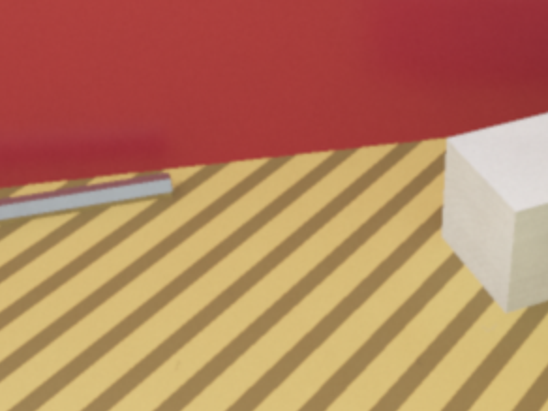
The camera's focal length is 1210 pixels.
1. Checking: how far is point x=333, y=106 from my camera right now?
about 26.2 centimeters
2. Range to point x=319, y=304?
about 22.7 centimeters
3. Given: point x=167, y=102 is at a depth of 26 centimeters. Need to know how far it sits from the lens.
26 centimeters
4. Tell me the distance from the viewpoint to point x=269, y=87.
about 26.1 centimeters
